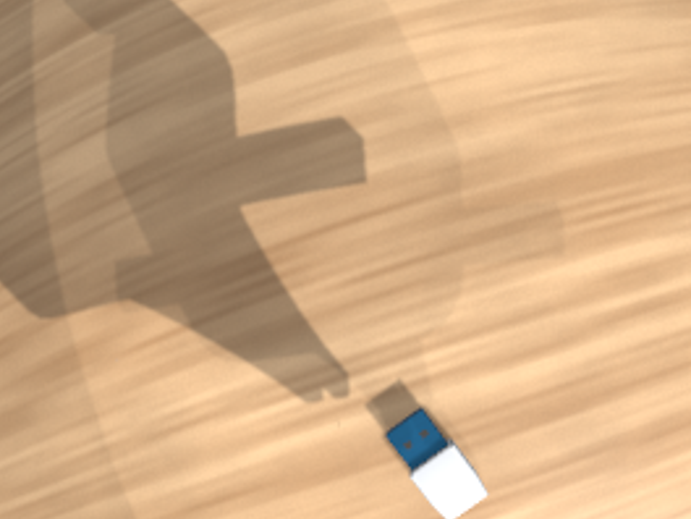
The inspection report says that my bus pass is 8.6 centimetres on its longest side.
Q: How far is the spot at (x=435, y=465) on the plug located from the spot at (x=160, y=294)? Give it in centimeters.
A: 9
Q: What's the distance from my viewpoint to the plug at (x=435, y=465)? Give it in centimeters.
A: 14.3
